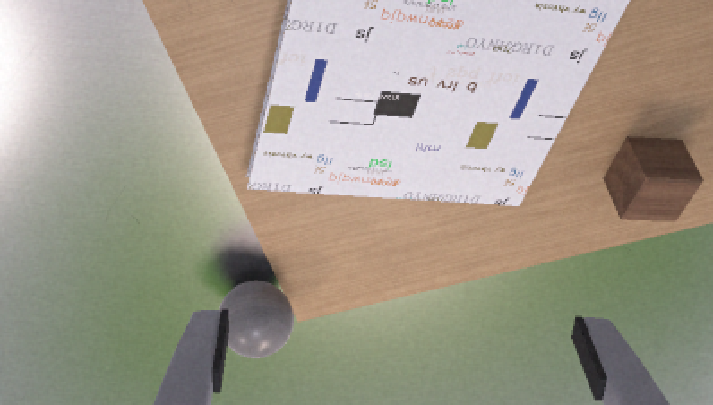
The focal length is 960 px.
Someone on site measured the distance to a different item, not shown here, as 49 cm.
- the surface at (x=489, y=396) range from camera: 78 cm
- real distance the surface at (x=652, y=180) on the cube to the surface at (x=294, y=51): 22 cm
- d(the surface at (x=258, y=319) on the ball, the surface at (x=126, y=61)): 19 cm
